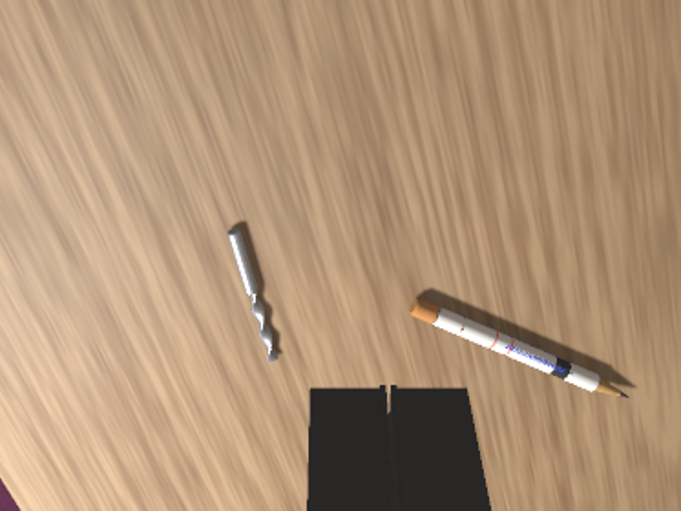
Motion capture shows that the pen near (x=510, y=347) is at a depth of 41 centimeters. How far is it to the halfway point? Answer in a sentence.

That comes to 20.5 centimeters.

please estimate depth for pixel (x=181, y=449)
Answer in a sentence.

The depth is 45.8 centimeters.

